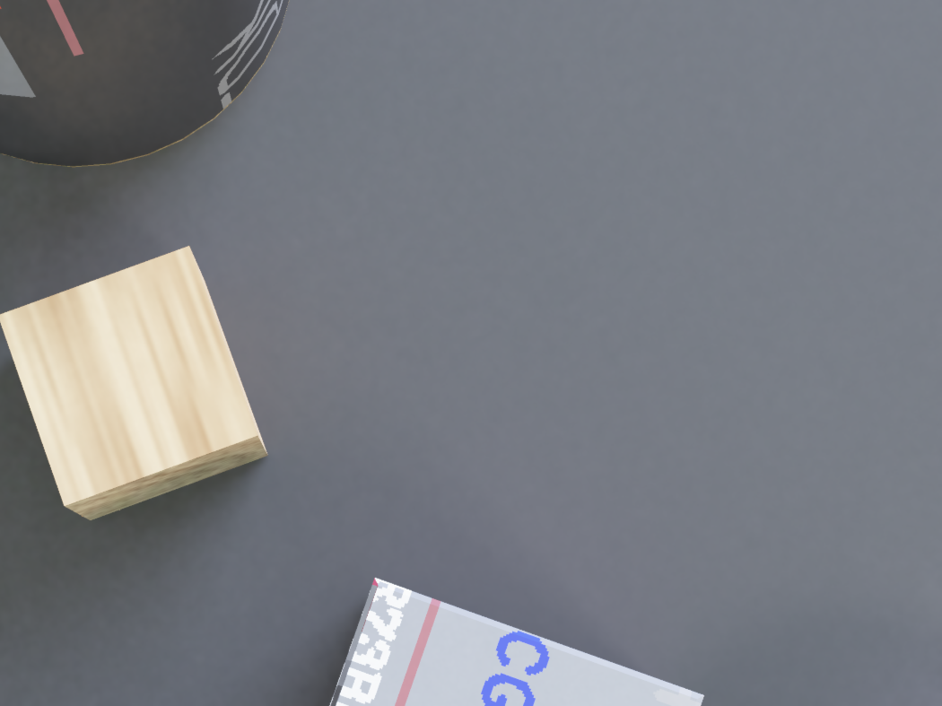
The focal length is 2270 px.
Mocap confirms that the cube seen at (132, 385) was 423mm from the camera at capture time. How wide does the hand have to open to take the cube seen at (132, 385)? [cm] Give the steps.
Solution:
Distance from the camera ≈ 42.3 cm (from the question)
Edge pixels: (35, 420), (229, 350)
Apparent size = √((229 - 35)² + (420 - 350)²) = 206 px
Actual size = distance from the camera × apparent size / focal length = 42.3 × 206 / 2270 = 3.8 cm
